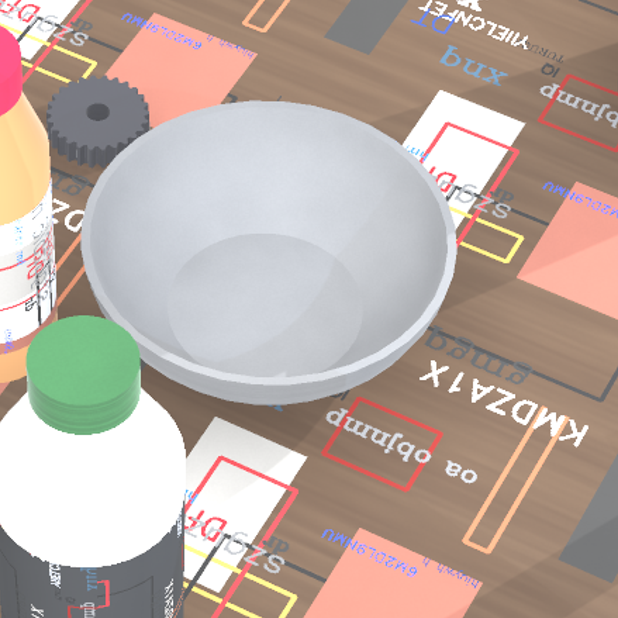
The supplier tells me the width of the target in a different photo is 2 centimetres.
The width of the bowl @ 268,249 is 12 centimetres.
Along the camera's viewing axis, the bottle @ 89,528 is 69.8 centimetres out.
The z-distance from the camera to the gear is 92.4 centimetres.
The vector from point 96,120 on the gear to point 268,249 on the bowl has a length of 8.7 centimetres.
